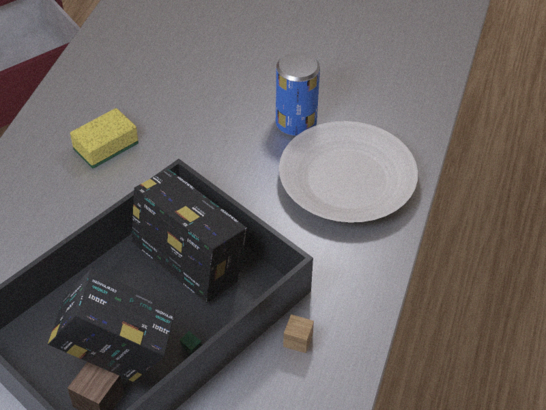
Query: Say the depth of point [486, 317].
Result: 2.039 m.
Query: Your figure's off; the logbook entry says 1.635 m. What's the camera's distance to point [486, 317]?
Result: 1.635 m.
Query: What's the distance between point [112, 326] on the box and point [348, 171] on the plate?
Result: 0.403 m.
